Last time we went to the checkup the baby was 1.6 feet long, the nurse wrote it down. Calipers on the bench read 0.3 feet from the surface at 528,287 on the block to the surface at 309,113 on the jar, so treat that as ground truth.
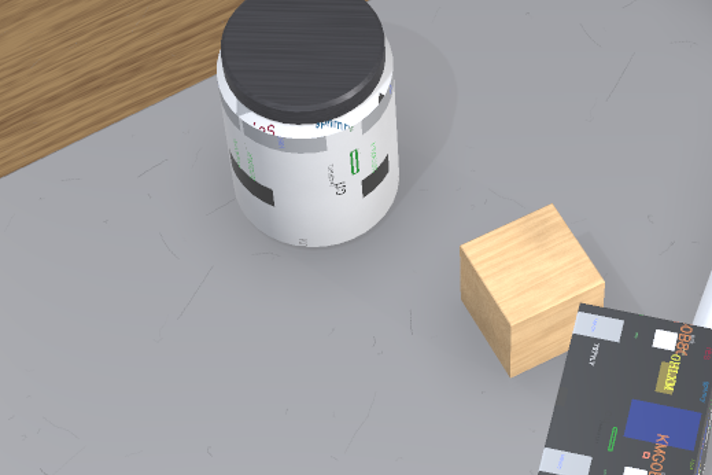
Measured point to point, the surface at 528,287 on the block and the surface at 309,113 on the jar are 0.3 feet apart.
